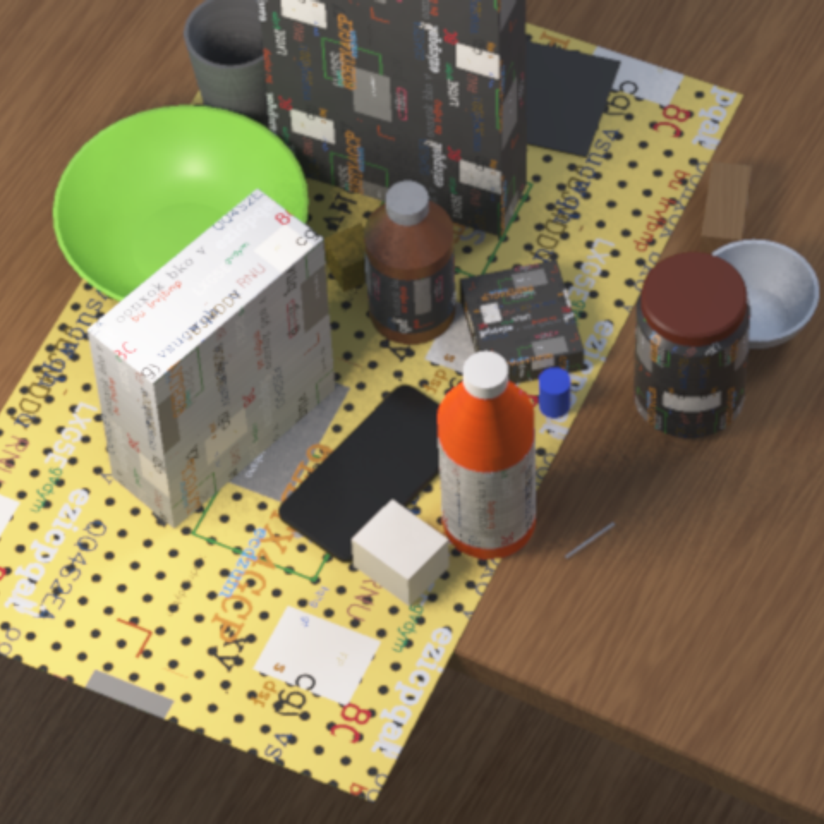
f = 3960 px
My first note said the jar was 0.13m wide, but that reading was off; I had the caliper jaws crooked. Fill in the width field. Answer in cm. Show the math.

Depth ≈ 279.5 cm
Edge pixels: (636, 343), (748, 346)
Apparent size = √((748 - 636)² + (346 - 343)²) = 112 px
Real size = depth × apparent size / focal length = 279.5 × 112 / 3960 = 7.9 cm
